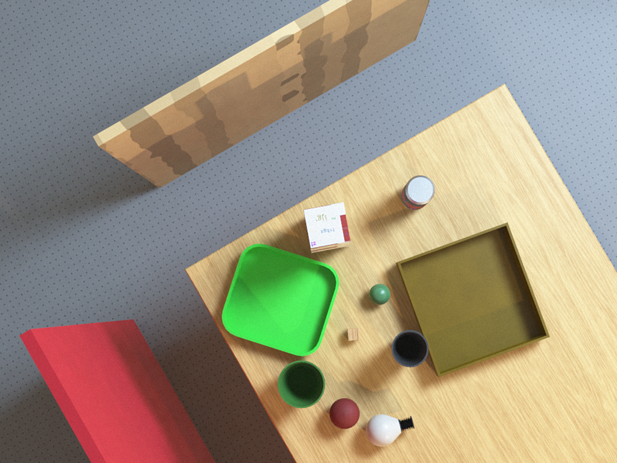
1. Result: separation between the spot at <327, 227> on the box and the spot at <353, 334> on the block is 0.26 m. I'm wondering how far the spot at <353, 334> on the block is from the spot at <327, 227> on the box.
0.26 m.
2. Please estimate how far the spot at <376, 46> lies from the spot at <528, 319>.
~0.81 m.
